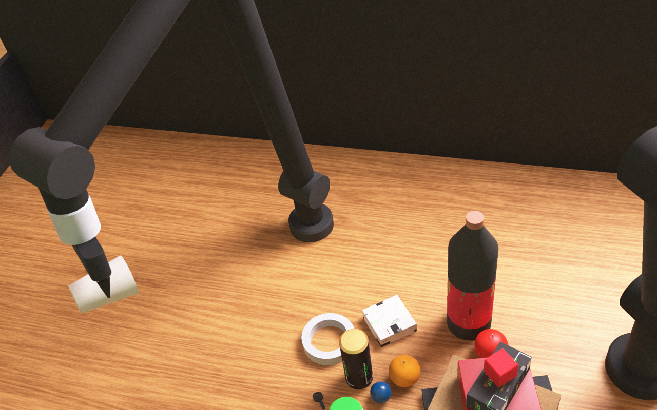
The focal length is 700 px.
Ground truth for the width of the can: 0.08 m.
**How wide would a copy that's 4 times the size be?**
0.32 m.

